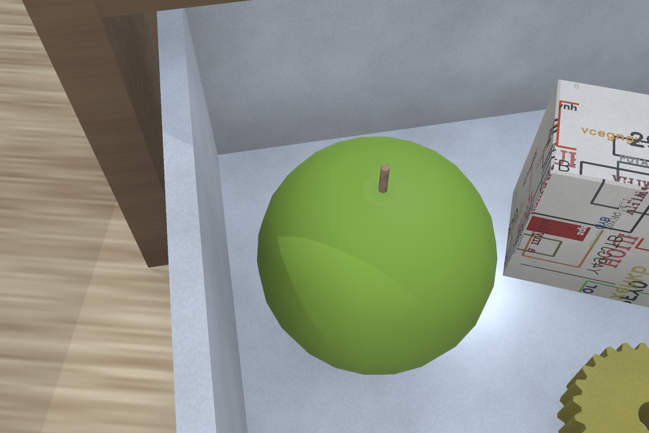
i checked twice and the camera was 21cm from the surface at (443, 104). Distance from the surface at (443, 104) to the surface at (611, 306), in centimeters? 8cm
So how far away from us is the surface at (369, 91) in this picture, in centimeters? 19.9cm
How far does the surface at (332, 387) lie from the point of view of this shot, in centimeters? 16.7cm
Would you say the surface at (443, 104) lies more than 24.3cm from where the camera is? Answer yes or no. no
